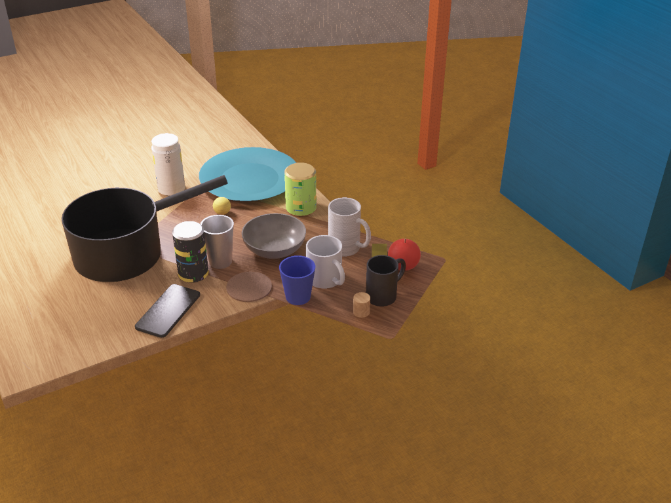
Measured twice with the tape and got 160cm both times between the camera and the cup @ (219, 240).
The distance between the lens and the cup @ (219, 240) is 160cm.
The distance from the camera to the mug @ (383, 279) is 153cm.
